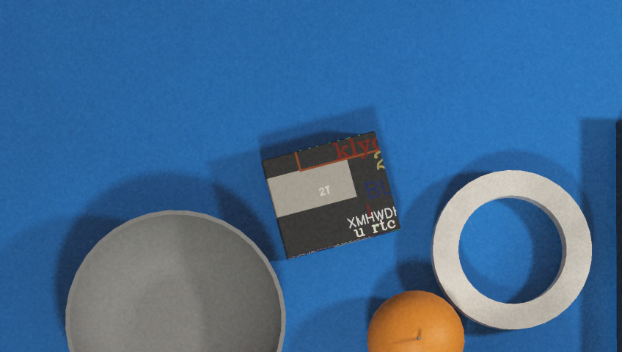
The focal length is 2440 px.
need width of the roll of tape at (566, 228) I'd put it at 11cm.
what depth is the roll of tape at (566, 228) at About 171cm from the camera.
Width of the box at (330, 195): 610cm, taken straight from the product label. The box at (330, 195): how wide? That 610cm doesn't fit this picture. I'd estimate 8cm.
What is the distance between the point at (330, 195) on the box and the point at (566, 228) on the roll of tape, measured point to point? 17cm
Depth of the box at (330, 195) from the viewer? About 170cm.
